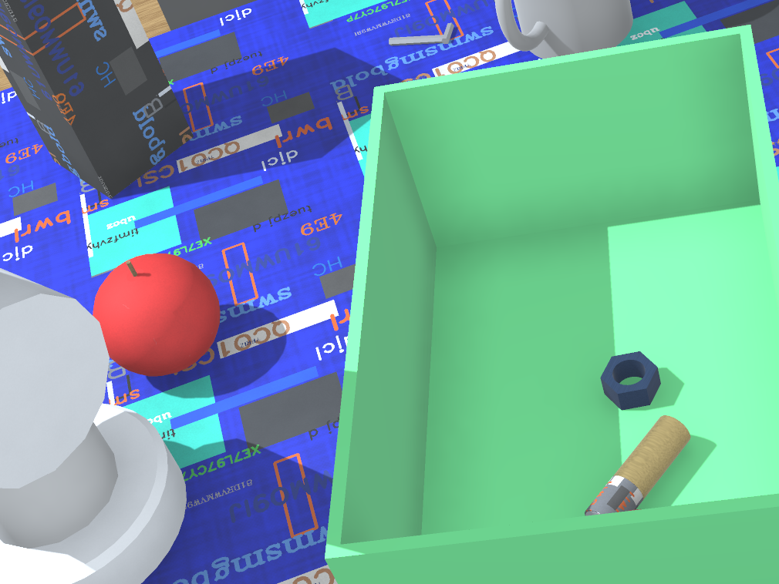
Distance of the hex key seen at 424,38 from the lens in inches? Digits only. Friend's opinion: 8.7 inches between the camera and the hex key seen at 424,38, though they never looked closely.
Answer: 40.3
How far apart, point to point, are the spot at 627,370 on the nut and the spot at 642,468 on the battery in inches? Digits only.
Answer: 2.9
